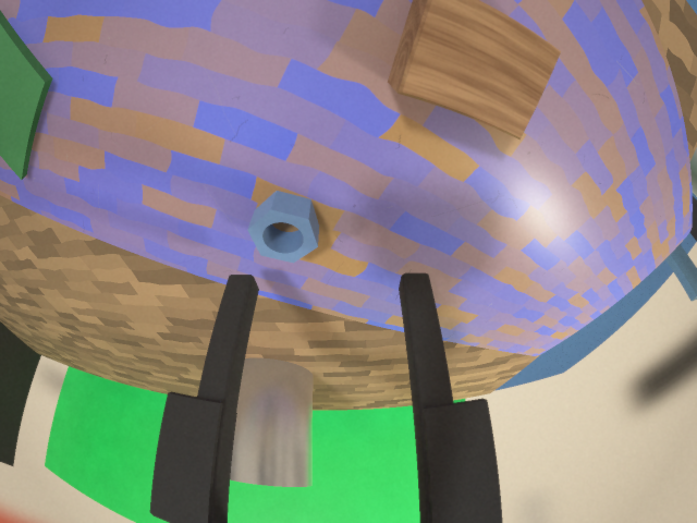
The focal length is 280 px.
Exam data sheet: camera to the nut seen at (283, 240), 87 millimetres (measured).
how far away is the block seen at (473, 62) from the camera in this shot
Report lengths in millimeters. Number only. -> 40
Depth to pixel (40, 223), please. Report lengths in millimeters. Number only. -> 76
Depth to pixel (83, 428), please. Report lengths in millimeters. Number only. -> 279
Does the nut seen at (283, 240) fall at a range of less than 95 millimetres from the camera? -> yes
